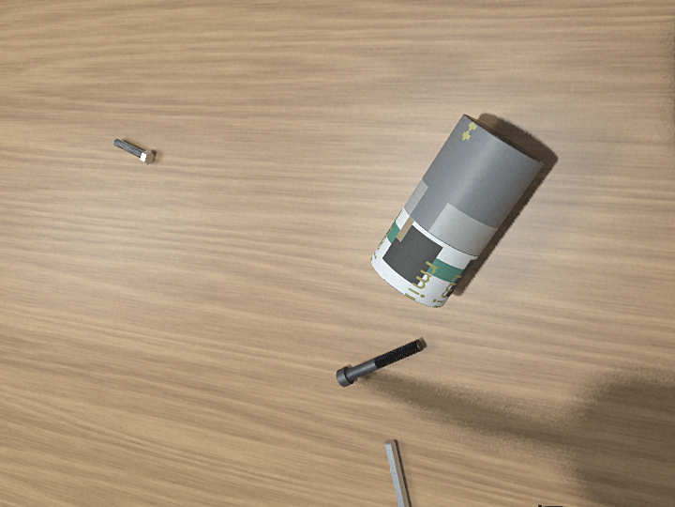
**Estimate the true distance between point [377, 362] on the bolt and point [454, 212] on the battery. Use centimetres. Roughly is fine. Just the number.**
6

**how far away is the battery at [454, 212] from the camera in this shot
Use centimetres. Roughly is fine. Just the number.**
17

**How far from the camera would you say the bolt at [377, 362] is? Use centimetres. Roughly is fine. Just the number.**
21

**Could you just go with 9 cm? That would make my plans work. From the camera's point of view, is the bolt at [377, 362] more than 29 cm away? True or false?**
false

